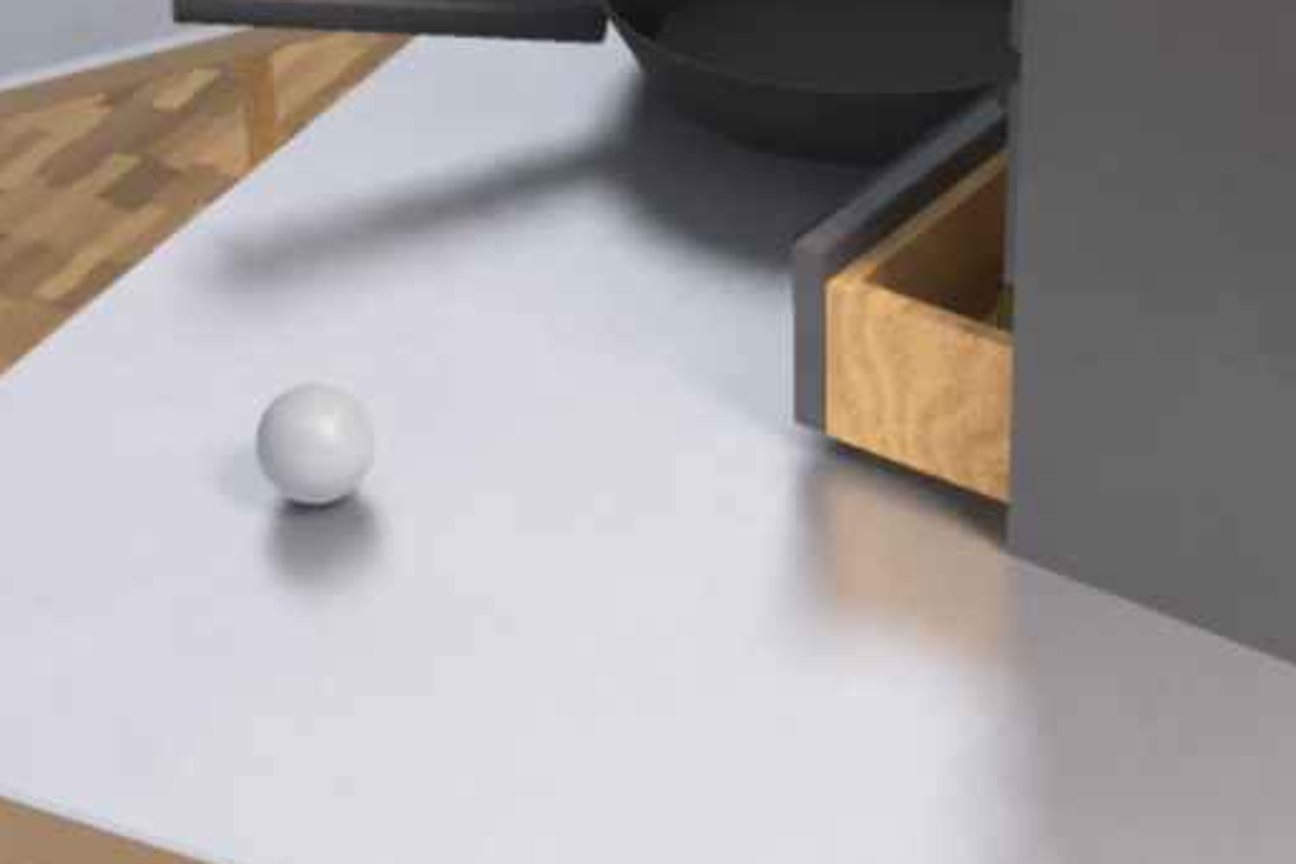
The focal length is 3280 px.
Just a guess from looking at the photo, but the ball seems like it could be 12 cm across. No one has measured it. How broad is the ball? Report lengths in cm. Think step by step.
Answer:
Distance ≈ 108.1 cm
Edges: (254, 443), (375, 443)
Span in the image = 375 - 254 = 121 px
Actual span = distance × span in the image / focal length = 108.1 × 121 / 3280 = 4.0 cm
